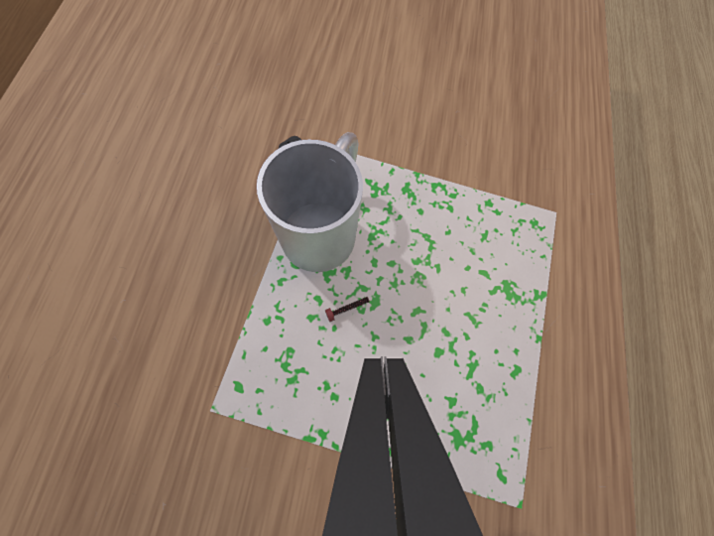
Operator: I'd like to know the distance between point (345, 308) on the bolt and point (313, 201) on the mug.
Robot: 10.4 cm
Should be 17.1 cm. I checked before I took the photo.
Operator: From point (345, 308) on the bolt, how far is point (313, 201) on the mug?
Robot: 17.1 cm
